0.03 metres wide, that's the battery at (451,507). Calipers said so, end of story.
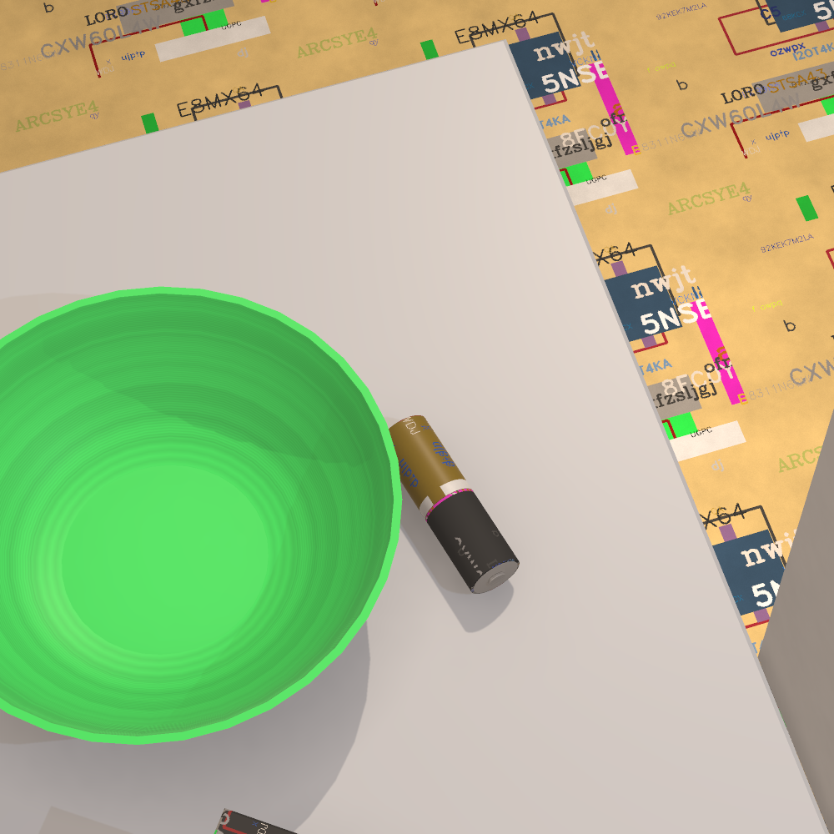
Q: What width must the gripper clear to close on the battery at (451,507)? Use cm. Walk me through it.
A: Physical size = 3.0 cm, as given
Answer: 3.0 cm
